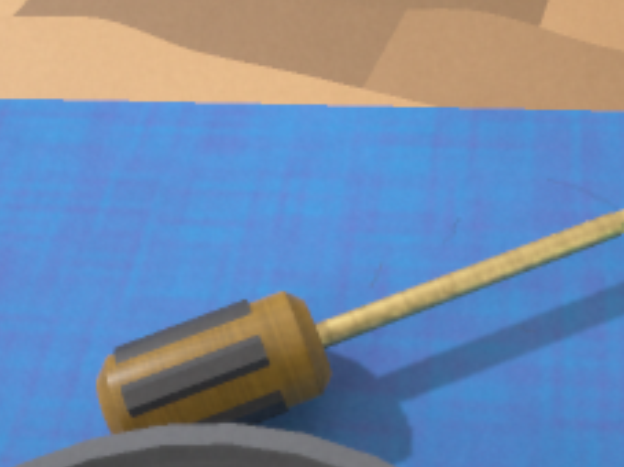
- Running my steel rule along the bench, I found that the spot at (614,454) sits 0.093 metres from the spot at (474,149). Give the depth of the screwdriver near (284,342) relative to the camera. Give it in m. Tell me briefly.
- The camera is separated from the screwdriver near (284,342) by 0.17 metres.
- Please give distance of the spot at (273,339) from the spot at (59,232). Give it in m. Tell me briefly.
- Between the spot at (273,339) and the spot at (59,232), the distance is 0.089 metres.
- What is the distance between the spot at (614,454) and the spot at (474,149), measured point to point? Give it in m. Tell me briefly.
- A string stretched from the spot at (614,454) to the spot at (474,149) would measure 0.093 metres.
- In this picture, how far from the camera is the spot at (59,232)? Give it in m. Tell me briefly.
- The distance between the lens and the spot at (59,232) is 0.23 metres.
